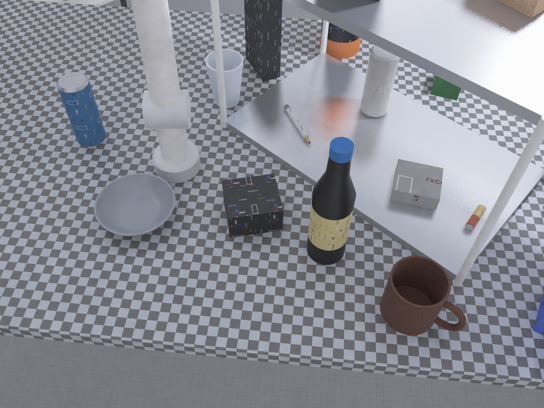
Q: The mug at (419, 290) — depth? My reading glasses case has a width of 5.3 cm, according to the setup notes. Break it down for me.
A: True size ≈ 9.3 cm
Edges: (381, 298), (449, 291)
Size in the image = √((449 − 381)² + (298 − 291)²) = 68 px
Focal length ≈ 540 px
Distance from the camera = focal length × true size / size in the image = 540 × 9.3 / 68 = 73.9 cm
